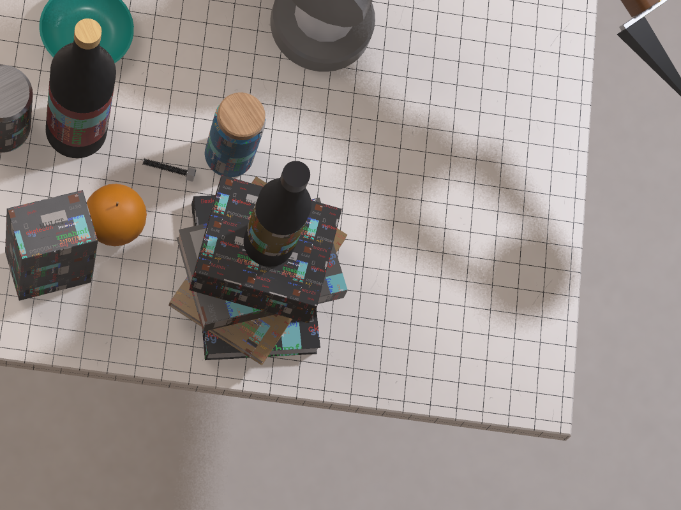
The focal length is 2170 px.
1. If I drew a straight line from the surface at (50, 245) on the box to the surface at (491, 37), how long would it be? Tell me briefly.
Roughly 0.69 m.
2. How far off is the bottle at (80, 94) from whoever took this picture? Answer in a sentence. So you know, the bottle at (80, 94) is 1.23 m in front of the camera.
The answer is 1.23 m.
